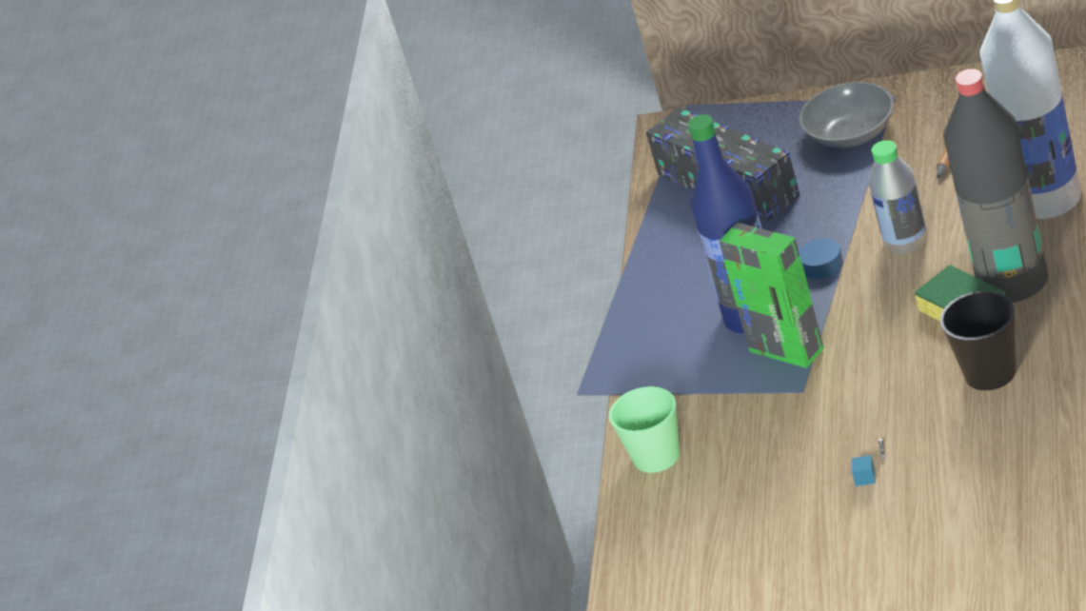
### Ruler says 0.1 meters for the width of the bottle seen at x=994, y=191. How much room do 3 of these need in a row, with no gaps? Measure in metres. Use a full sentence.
It works out to 0.3 meters.

